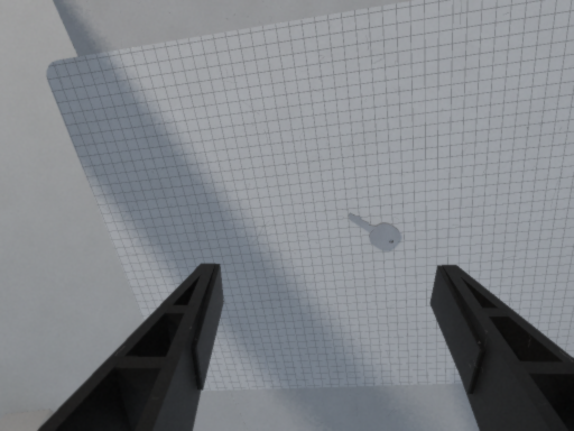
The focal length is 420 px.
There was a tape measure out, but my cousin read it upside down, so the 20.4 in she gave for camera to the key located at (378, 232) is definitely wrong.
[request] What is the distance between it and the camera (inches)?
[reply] 14.8 in
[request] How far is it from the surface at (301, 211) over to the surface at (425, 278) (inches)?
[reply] 5.3 in
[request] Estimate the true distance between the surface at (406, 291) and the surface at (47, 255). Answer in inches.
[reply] 47.4 in
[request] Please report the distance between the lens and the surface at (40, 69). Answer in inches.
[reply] 39.7 in
